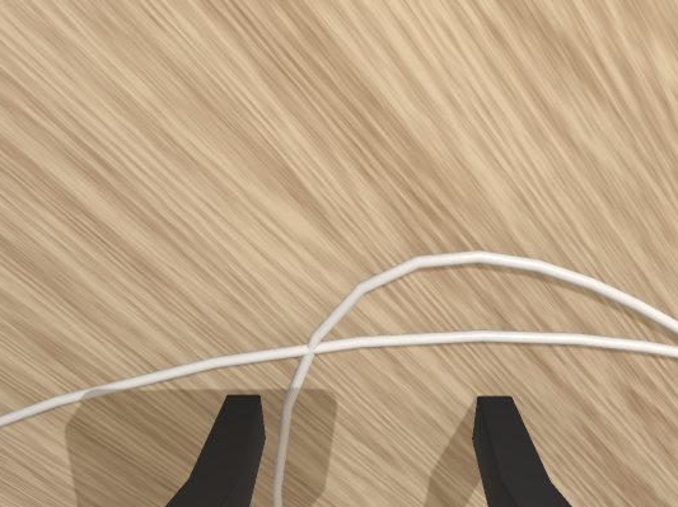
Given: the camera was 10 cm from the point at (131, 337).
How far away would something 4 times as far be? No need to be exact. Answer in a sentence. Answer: That comes to 40 cm.
